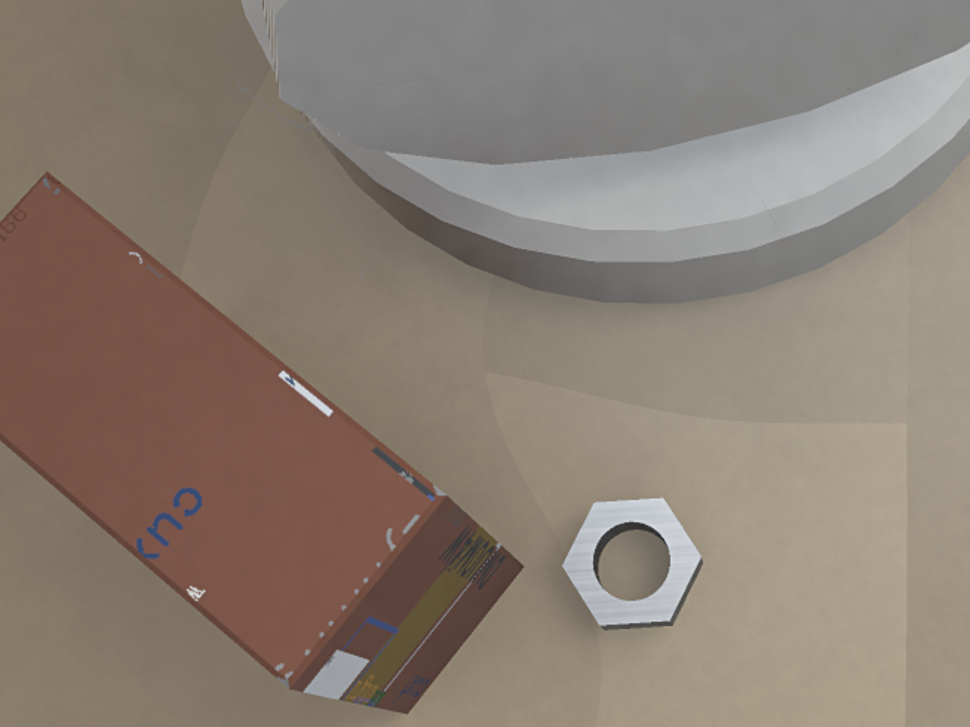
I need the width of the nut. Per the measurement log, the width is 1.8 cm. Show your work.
Physical span ≈ 1.8 cm (given)
There's nothing to calculate: the width is 1.8 cm.
